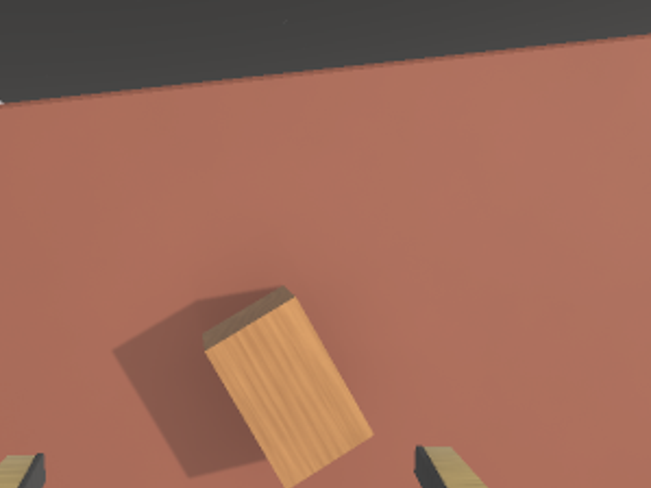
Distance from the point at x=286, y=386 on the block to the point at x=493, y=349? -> approx 90 mm
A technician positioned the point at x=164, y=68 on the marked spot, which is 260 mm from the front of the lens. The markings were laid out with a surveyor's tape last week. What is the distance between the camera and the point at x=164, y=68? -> 260 mm from the camera.
